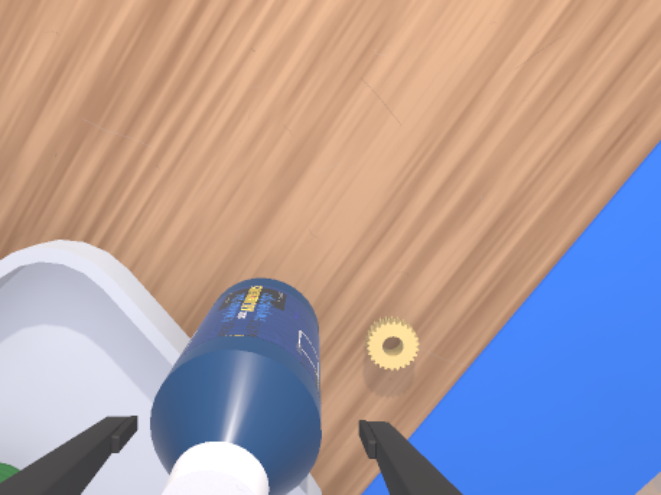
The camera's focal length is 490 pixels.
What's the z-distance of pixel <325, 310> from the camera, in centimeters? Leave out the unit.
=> 26.5
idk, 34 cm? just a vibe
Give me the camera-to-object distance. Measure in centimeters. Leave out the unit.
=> 26.5
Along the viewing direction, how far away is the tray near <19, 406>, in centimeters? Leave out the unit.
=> 26.7
